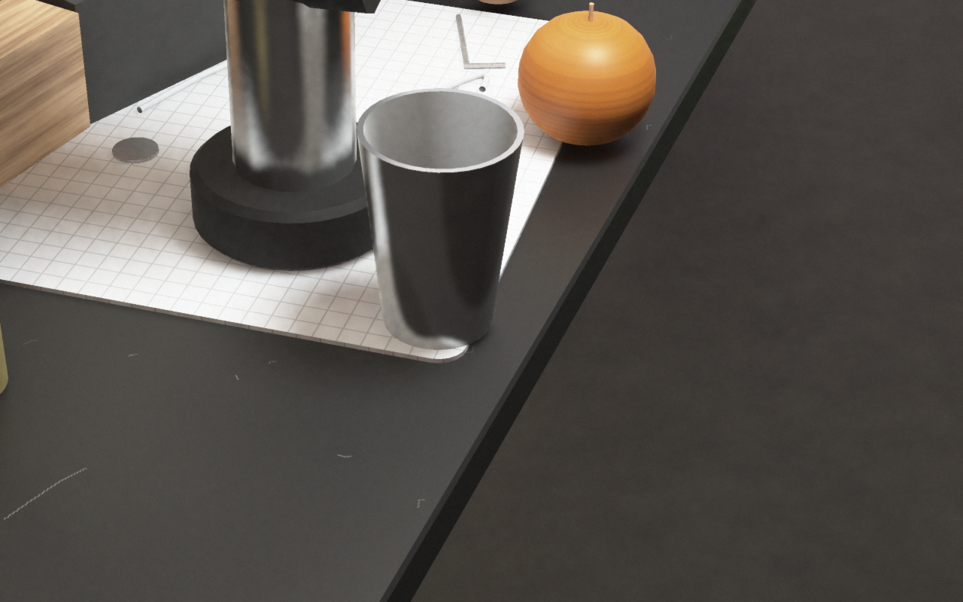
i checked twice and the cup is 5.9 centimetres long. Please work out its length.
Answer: 5.9 centimetres
